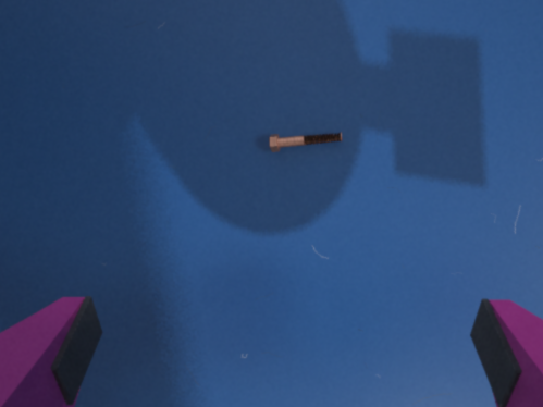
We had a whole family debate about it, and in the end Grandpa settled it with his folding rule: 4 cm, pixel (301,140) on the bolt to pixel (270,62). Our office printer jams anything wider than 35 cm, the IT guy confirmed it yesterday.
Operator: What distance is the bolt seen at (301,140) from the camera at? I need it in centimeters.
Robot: 20 cm
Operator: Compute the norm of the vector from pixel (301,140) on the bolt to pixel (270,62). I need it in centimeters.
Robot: 4 cm
